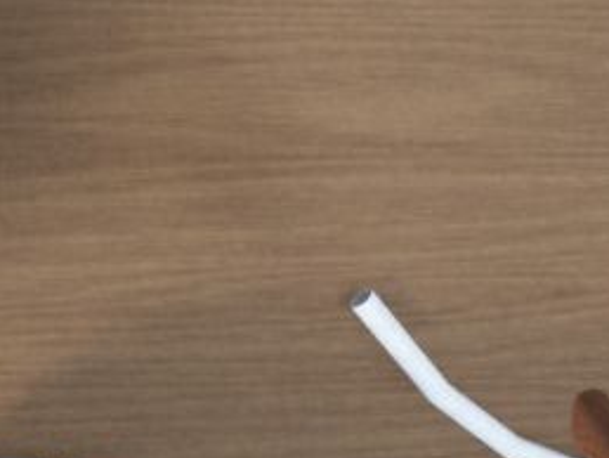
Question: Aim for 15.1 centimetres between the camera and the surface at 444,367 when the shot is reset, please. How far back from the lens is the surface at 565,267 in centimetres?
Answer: 22.8 centimetres

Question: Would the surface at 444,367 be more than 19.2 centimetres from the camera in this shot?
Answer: yes

